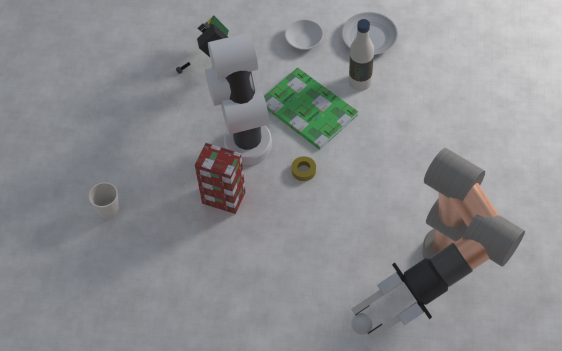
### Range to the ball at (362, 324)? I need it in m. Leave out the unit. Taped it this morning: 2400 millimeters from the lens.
2.4

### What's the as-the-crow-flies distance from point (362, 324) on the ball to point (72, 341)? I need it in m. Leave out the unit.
0.83

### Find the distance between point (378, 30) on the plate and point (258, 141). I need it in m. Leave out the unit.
0.6

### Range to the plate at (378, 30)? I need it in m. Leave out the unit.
3.26

